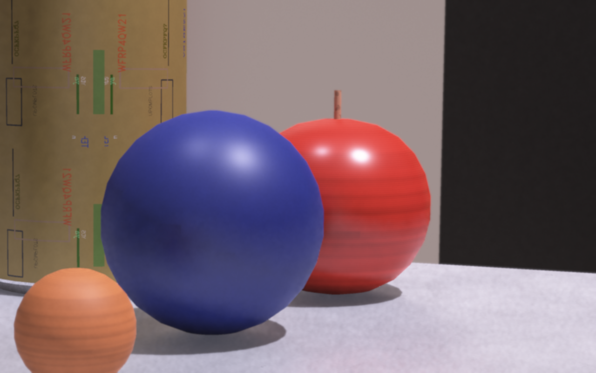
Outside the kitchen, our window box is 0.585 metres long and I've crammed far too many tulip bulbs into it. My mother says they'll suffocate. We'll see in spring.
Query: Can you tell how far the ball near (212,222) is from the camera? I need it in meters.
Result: 0.355
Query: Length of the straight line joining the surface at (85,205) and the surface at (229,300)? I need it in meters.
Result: 0.097
